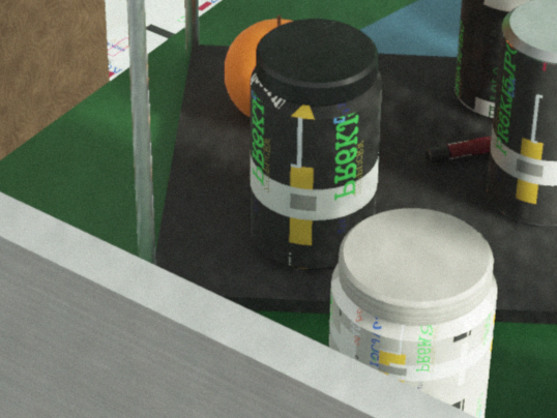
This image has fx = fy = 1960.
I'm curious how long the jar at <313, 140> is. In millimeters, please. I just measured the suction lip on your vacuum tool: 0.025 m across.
140
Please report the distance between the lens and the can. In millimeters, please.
1091
